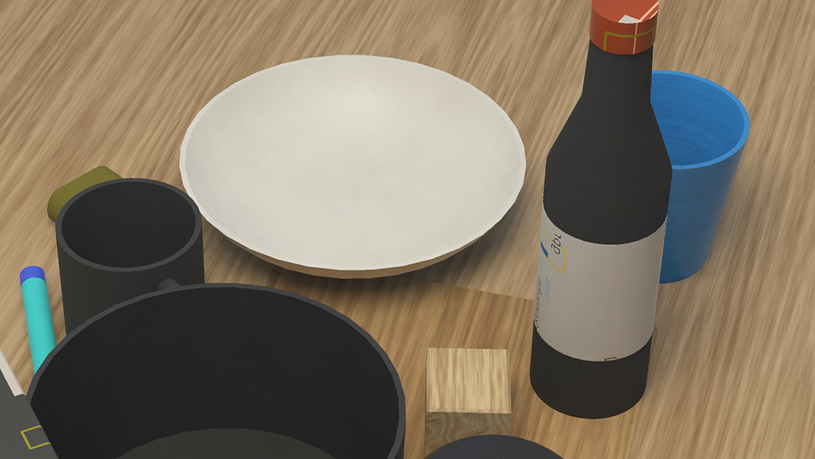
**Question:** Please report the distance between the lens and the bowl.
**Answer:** Approx. 1289 millimetres.

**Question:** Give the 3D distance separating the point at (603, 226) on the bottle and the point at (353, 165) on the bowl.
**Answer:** Approx. 260 millimetres.

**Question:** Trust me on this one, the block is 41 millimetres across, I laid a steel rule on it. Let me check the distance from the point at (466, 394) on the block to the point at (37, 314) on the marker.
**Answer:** Approx. 234 millimetres.

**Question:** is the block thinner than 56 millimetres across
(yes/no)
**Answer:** Yes.

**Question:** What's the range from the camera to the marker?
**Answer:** Approx. 1176 millimetres.

